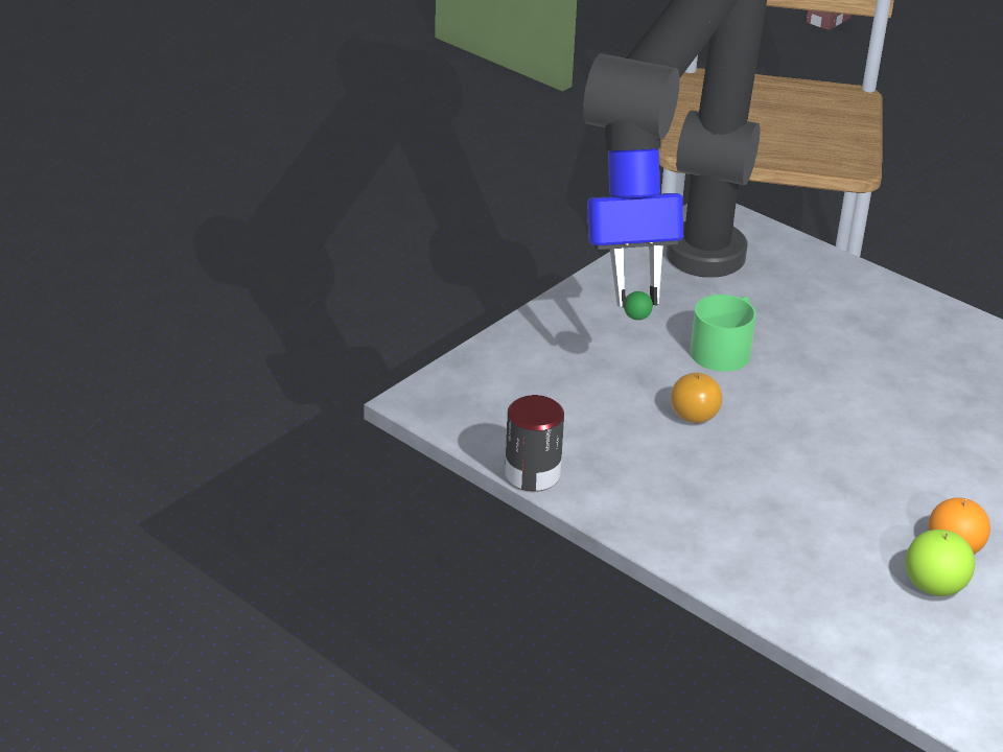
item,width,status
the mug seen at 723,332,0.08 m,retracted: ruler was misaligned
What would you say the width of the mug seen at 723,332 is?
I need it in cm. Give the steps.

Distance from the camera: about 252.9 cm
Edges: (693, 329), (752, 336)
Size in the image = sqrt((752 - 693)^2 + (336 - 329)^2) = 59 px
Focal length: about 1760 px
True size = distance from the camera * size in the image / focal length = 252.9 * 59 / 1760 = 8.5 cm
